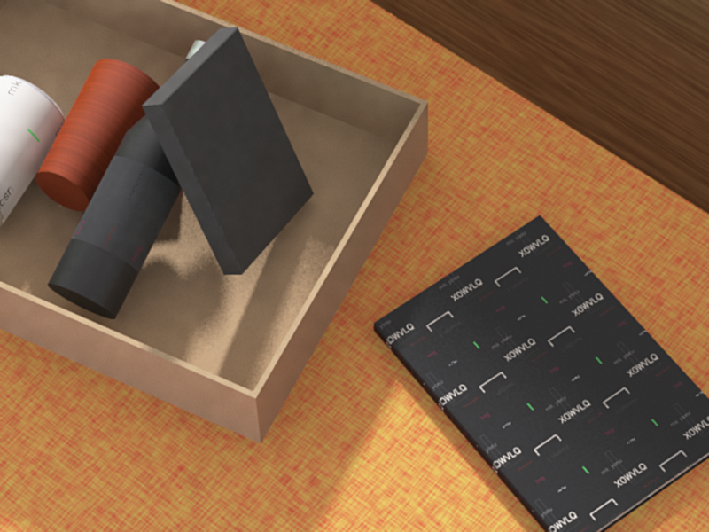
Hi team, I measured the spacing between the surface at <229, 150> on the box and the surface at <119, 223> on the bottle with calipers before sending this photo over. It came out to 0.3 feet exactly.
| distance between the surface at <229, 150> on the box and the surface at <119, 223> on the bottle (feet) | 0.3 |
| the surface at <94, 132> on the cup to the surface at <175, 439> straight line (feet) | 0.8 |
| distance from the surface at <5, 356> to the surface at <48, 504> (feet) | 0.4 |
